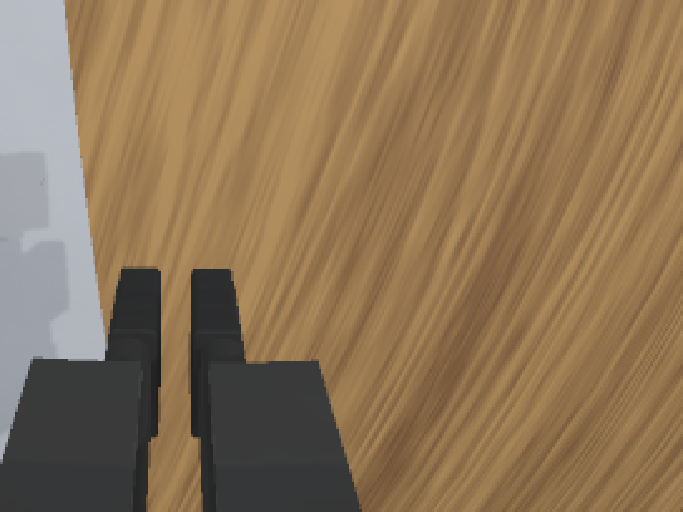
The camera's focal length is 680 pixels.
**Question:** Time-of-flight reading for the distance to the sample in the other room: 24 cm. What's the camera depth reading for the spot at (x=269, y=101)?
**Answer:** around 21.8 cm

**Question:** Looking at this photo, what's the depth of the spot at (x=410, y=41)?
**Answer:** around 22.2 cm

